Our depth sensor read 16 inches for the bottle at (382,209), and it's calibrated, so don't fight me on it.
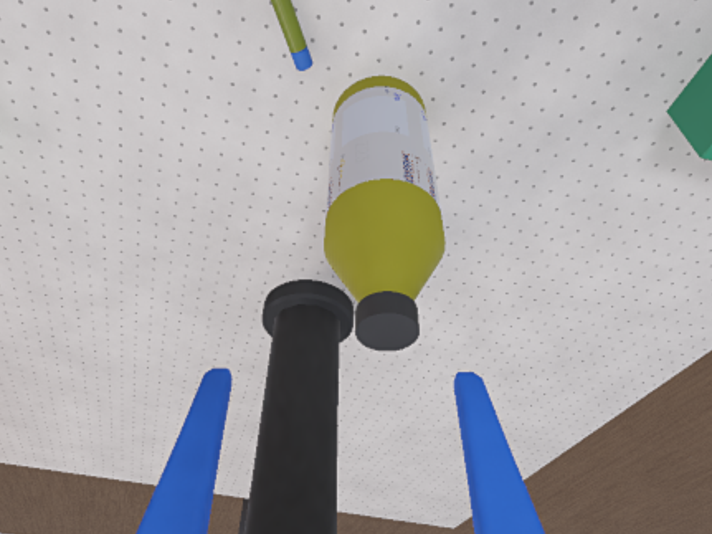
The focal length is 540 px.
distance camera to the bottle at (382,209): 16 inches
